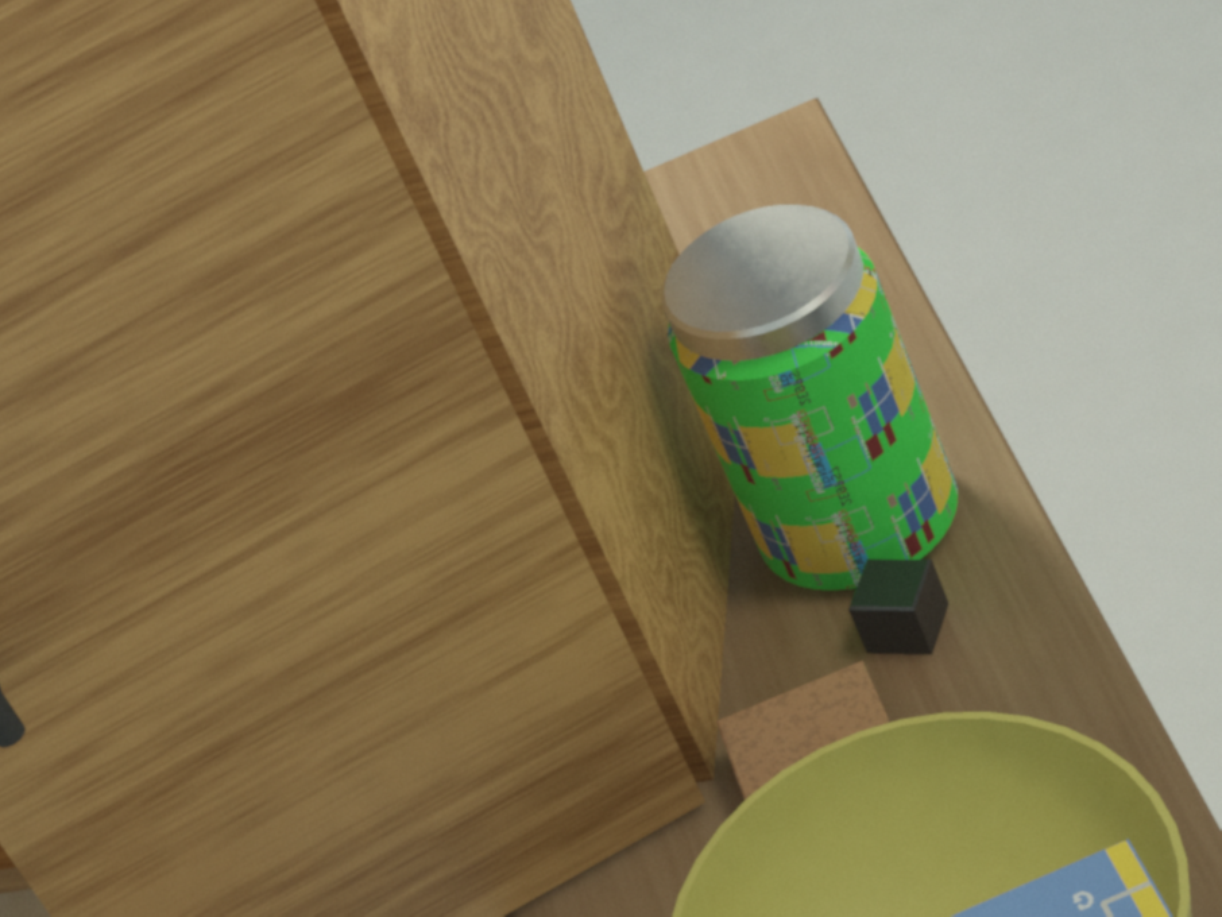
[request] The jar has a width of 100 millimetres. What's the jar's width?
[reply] 100 millimetres.
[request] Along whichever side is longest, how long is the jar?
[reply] Roughly 180 millimetres.
